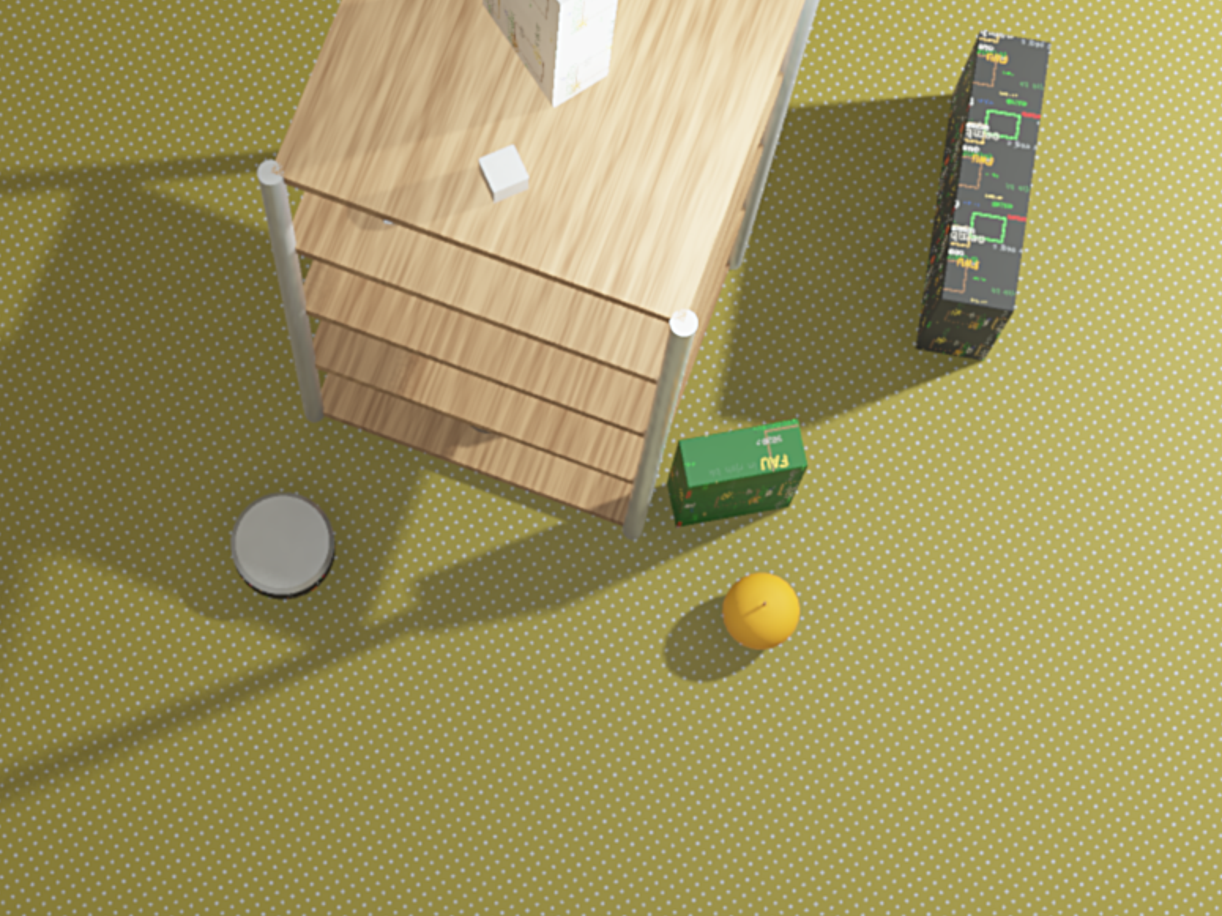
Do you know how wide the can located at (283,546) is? about 0.09 metres
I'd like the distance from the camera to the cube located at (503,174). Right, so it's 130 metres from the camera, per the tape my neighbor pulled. That 130 metres doesn't fit this picture. I'd estimate 2.12 metres.
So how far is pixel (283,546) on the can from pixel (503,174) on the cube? about 0.69 metres
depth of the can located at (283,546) about 2.72 metres
